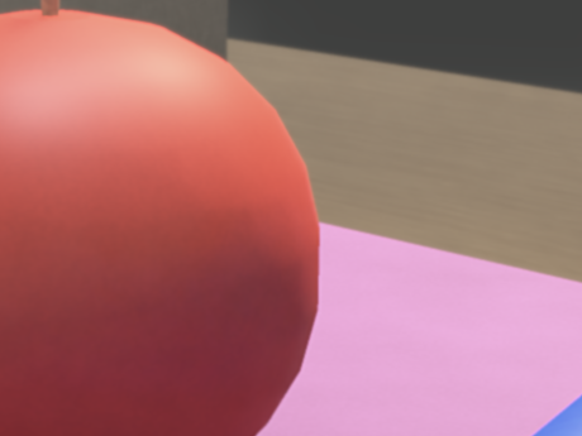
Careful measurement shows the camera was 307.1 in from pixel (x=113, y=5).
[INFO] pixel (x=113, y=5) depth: 307.1 in
